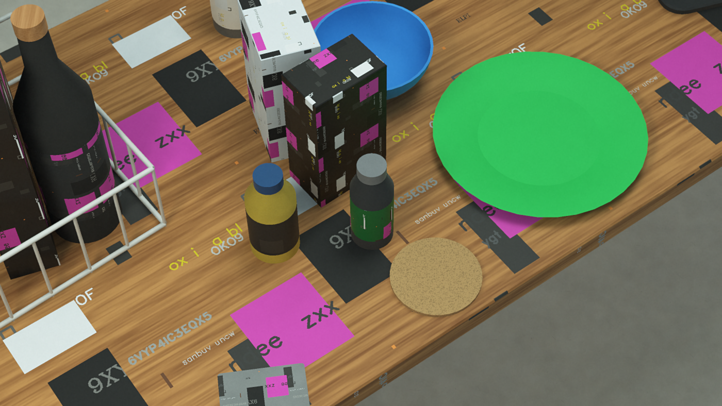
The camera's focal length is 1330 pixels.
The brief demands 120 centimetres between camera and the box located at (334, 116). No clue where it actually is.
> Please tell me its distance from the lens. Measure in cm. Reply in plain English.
I'd say 133cm.
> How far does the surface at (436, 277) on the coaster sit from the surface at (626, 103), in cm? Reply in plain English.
Roughly 31cm in a straight line.
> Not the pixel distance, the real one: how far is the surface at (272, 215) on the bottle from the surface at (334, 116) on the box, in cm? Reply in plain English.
Roughly 12cm.
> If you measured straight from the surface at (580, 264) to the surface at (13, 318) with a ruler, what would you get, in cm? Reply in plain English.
Somewhere around 129cm.
